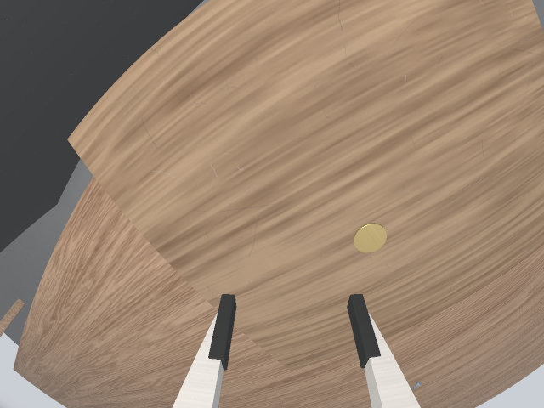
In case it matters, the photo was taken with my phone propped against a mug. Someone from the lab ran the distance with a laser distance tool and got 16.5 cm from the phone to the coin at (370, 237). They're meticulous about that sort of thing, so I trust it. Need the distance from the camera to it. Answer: 16.5 cm
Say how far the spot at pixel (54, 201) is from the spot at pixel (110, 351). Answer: 104.7 cm
